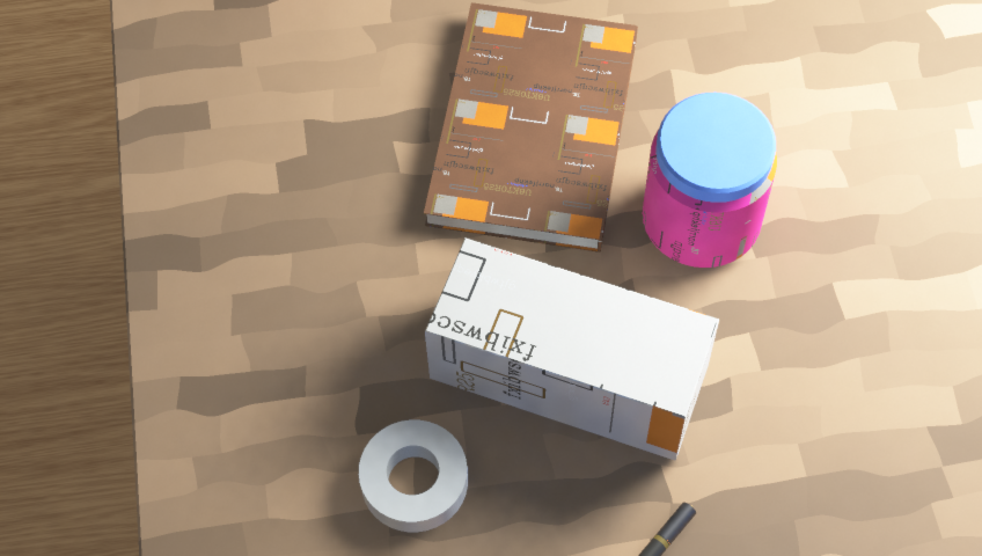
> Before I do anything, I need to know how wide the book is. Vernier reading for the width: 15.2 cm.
15.2 cm, as you mentioned.
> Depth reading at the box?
Depth: 130.8 cm.
